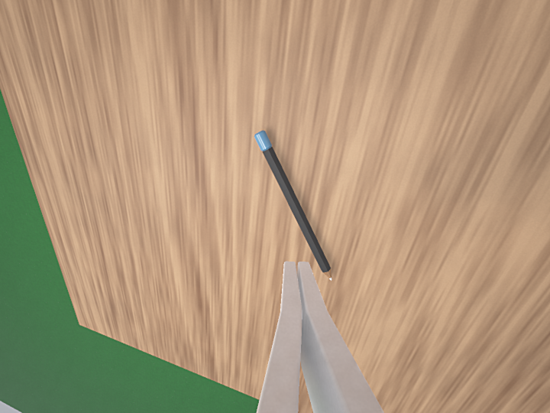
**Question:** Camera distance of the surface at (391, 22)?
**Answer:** 12.9 centimetres

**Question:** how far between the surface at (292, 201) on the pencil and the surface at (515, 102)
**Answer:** 12.7 centimetres

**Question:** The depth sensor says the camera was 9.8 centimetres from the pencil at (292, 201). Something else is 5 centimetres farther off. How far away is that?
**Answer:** 14.8 centimetres

